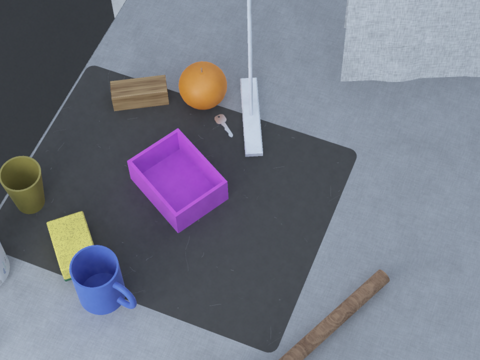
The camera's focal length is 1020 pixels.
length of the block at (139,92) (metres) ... 0.1
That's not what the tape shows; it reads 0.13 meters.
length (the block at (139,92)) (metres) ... 0.13
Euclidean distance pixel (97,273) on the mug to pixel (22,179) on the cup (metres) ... 0.28
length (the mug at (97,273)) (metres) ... 0.15
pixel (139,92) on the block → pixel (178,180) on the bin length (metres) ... 0.23
